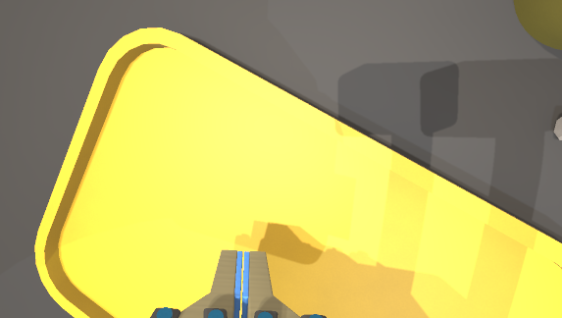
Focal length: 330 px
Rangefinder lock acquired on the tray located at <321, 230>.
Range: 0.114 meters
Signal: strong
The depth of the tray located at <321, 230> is 0.114 meters.
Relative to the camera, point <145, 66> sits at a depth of 0.118 meters.
